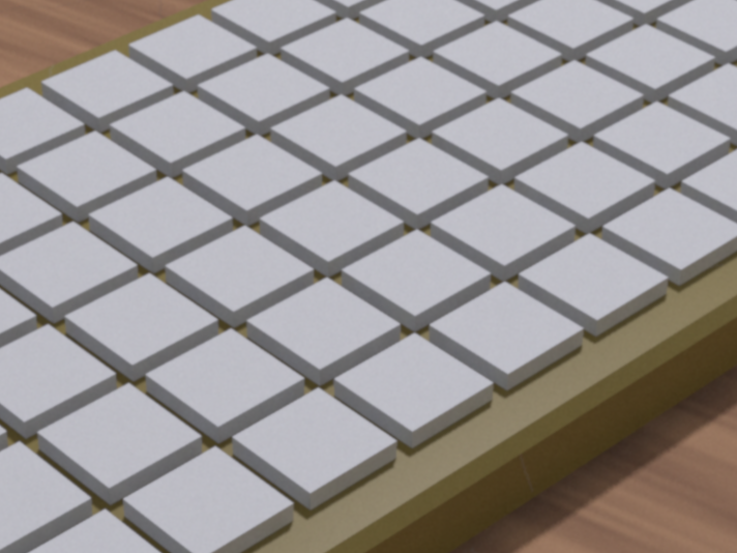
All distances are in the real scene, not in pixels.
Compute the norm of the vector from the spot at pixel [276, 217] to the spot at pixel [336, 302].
I get 24 mm.

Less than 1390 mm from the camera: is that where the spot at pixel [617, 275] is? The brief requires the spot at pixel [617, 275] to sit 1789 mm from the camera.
yes

